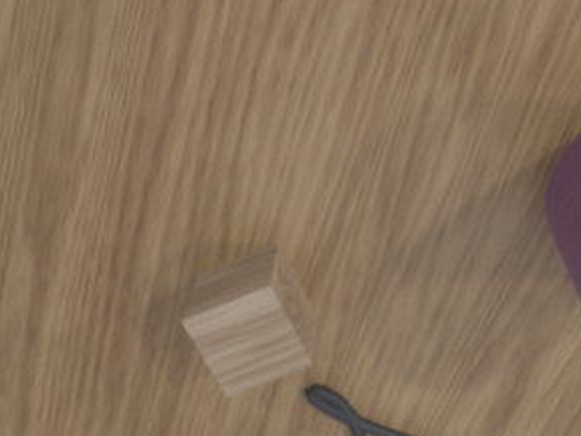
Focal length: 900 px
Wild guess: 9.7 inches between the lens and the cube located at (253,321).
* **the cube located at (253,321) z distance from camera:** 12.5 inches.
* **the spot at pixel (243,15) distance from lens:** 12.3 inches.
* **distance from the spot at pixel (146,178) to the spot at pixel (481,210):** 4.9 inches.
